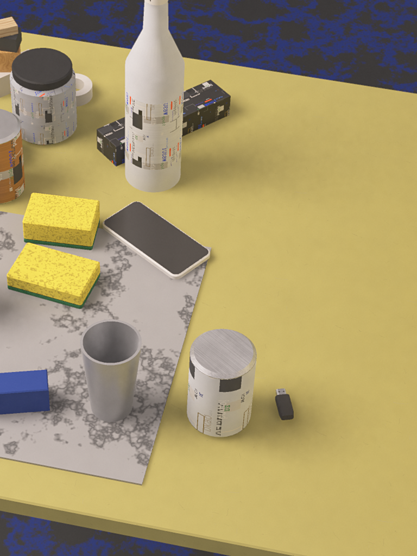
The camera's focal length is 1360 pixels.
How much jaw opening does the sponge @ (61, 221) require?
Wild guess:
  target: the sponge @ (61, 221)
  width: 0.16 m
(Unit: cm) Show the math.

Distance from the camera ≈ 176.0 cm
Endpoints: (58, 246), (64, 196)
Apparent size = √((64 - 58)² + (246 - 196)²) = 50 px
Real size = distance from the camera × apparent size / focal length = 176.0 × 50 / 1360 = 6.5 cm
